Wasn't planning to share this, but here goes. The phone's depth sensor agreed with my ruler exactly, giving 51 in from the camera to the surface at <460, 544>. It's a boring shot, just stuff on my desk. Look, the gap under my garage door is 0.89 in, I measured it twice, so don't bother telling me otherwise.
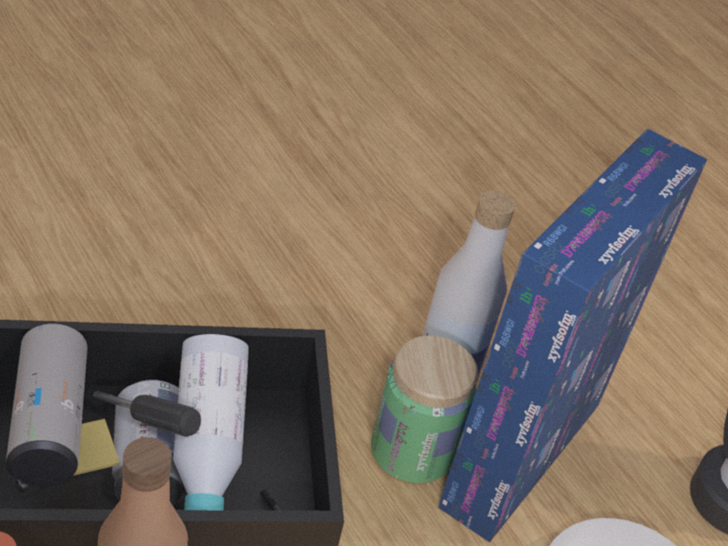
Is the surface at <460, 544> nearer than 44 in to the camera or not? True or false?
False
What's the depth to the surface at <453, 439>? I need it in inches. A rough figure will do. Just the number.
51
